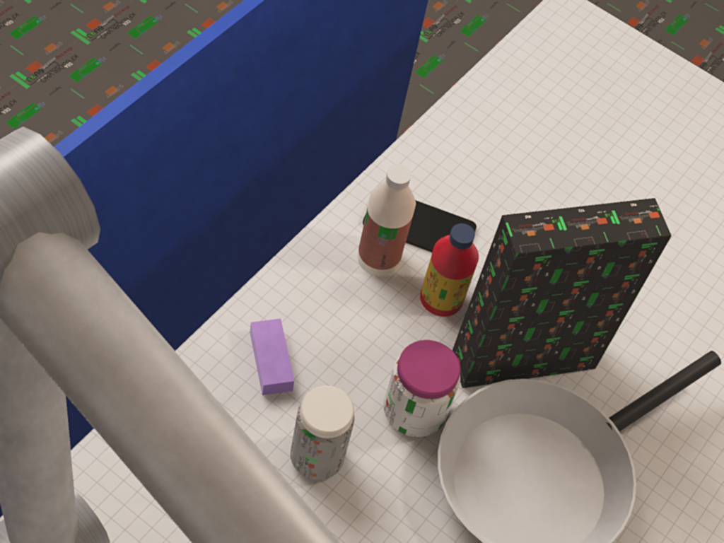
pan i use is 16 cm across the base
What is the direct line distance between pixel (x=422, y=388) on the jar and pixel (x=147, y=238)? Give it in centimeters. Approximately 60.7 cm
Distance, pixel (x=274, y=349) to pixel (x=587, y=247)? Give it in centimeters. Approximately 42.1 cm
